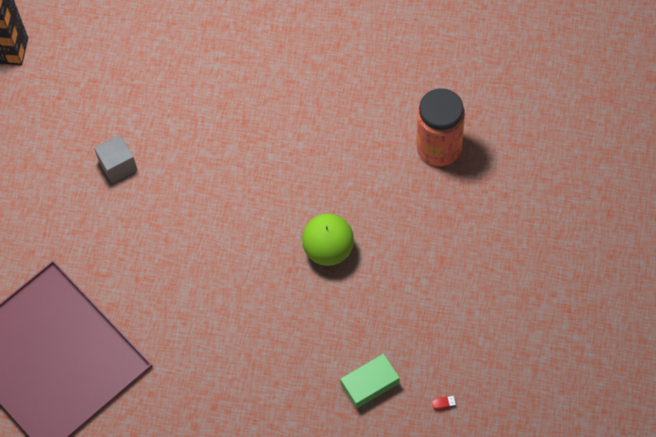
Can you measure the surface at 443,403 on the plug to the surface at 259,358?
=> 28cm
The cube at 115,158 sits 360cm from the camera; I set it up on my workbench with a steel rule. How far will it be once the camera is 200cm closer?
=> 160cm
